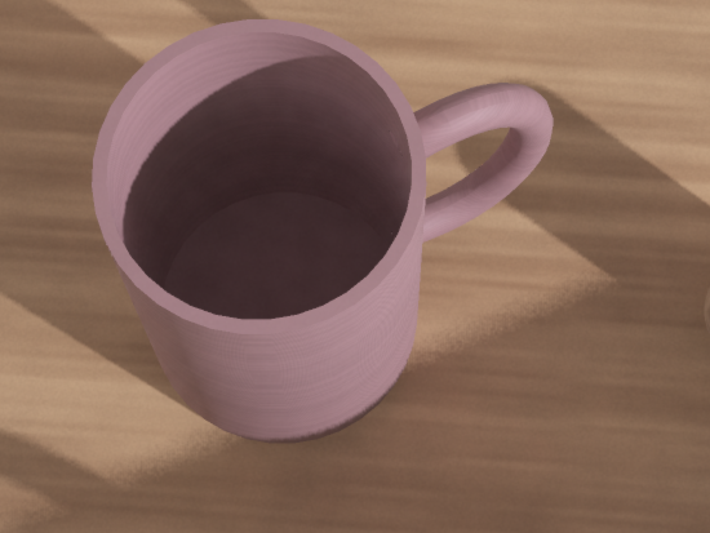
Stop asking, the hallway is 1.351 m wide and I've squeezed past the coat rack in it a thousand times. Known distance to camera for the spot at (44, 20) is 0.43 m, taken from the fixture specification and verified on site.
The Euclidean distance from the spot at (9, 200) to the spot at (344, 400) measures 0.092 m.
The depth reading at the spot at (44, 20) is 0.43 m.
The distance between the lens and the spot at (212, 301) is 0.407 m.
